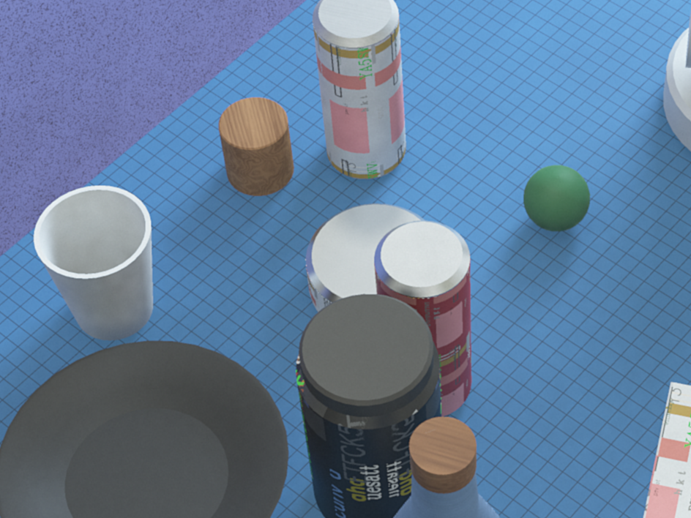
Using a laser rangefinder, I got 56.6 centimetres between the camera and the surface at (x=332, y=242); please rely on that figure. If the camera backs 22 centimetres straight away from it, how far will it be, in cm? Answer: 78.6
